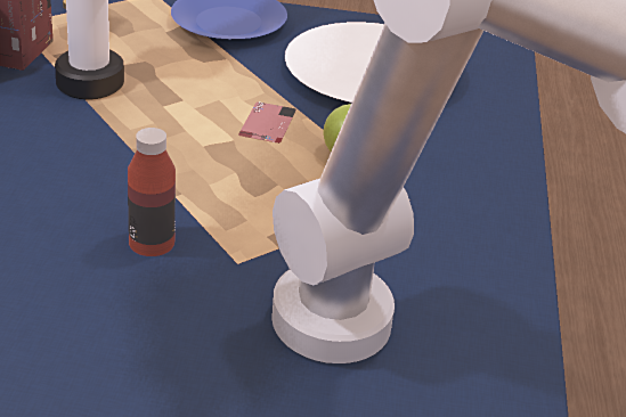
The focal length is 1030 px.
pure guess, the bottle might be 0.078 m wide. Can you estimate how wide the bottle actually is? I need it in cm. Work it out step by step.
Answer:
Distance from the camera ≈ 103.4 cm
Edge pixels: (128, 191), (175, 191)
Size in the image = 175 - 128 = 47 px
Actual size = distance from the camera * size in the image / focal length = 103.4 * 47 / 1030 = 4.7 cm
